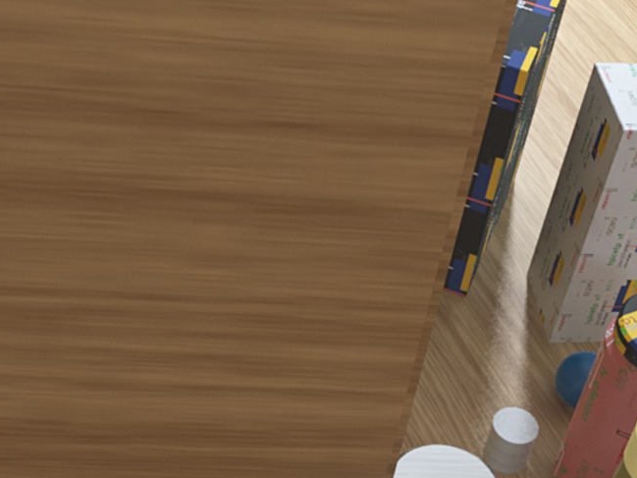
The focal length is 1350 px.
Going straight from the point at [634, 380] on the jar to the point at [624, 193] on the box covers 0.149 meters.
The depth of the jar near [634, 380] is 0.762 meters.
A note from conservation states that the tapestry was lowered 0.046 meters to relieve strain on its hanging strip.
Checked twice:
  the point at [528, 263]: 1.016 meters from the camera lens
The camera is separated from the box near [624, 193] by 0.864 meters.
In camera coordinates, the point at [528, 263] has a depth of 1.016 meters.
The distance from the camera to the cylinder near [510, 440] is 0.849 meters.
